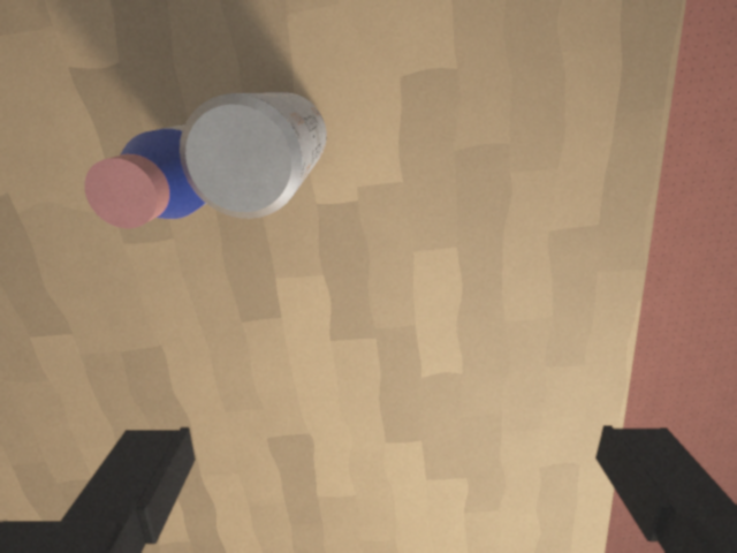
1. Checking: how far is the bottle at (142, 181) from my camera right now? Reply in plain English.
About 186 millimeters.
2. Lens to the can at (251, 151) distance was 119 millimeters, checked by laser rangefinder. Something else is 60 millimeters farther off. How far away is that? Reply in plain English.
That comes to 179 millimeters.
